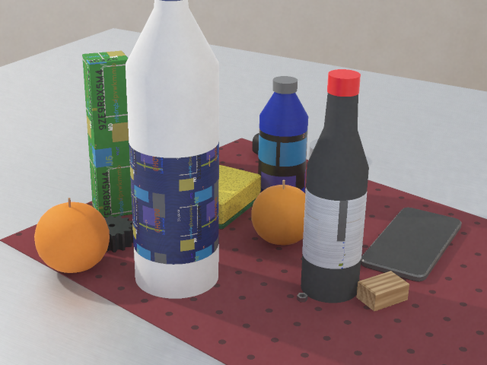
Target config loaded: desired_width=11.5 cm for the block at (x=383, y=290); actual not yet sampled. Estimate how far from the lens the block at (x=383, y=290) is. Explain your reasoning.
True span ≈ 3.3 cm
Opposite edges: (378, 275), (388, 306)
Apparent span = √((388 - 378)² + (306 - 275)²) = 33 px
Focal length ≈ 830 px
Distance = focal length × true span / apparent span = 830 × 3.3 / 33 = 83.0 cm
